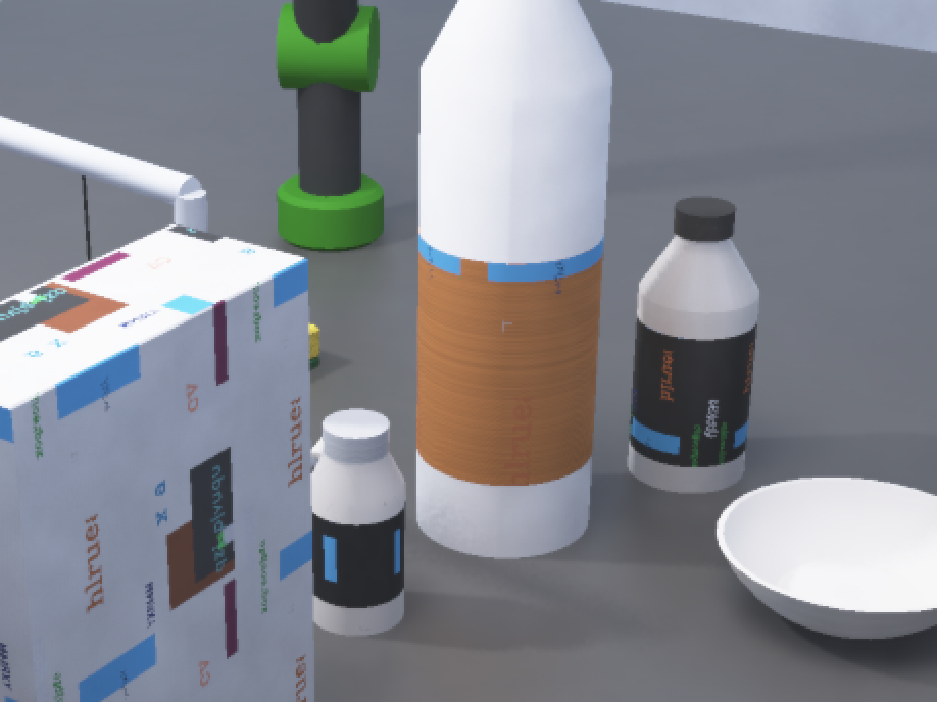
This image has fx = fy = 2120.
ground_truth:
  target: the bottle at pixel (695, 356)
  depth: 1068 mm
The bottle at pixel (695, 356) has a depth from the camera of 1068 mm.
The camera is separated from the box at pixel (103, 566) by 748 mm.
